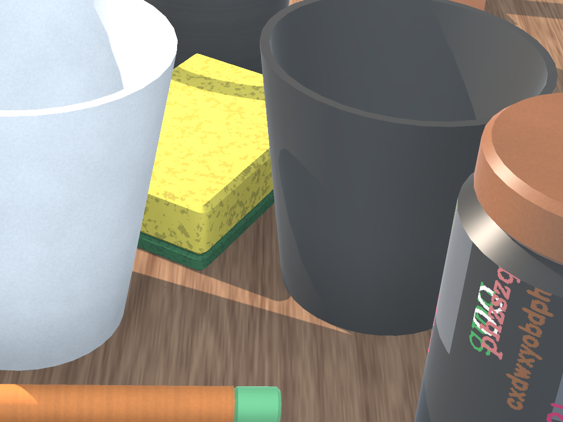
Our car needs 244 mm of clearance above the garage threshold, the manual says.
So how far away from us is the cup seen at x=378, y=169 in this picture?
350 mm

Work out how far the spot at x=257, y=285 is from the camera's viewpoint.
413 mm

